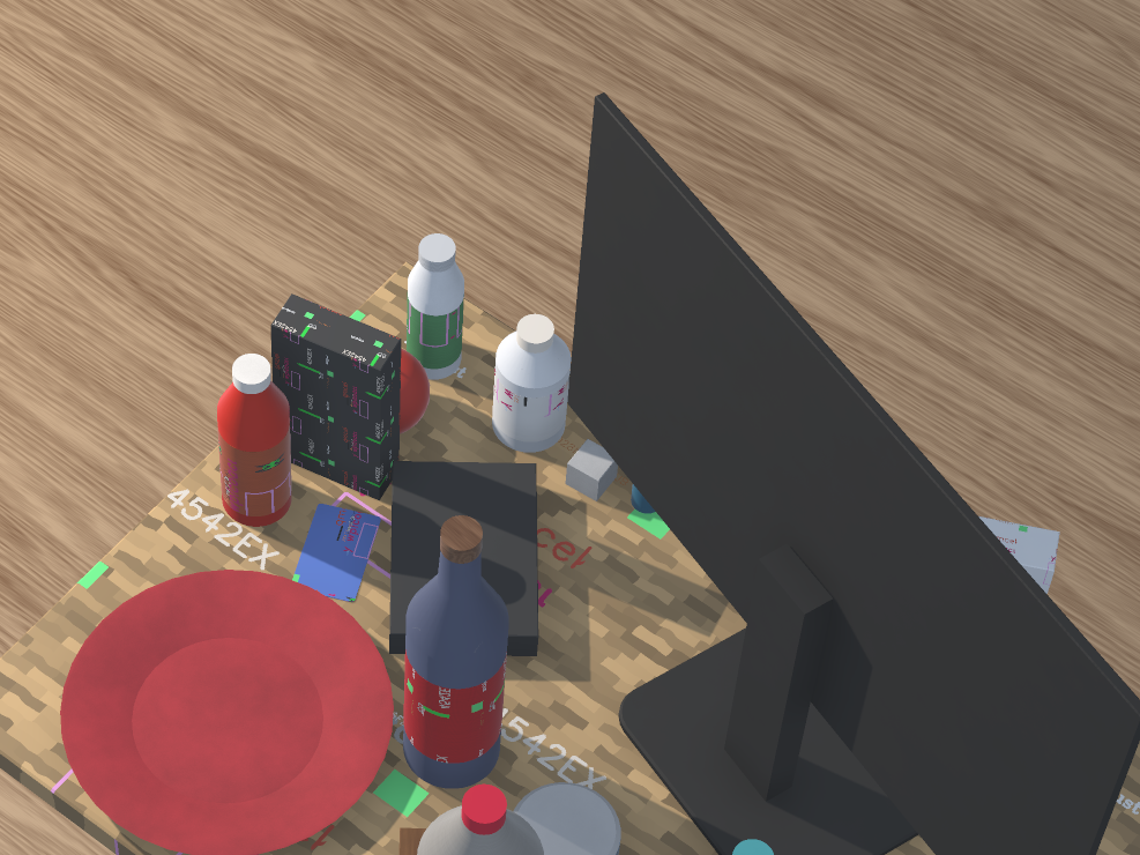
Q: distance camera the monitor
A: approximately 2.34 m
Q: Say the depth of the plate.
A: approximately 2.6 m
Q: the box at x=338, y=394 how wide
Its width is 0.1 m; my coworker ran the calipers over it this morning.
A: 0.1 m
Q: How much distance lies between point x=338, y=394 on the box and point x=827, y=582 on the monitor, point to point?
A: approximately 0.49 m
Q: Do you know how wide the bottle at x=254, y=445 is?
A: approximately 0.06 m
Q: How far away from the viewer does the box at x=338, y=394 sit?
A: approximately 2.71 m
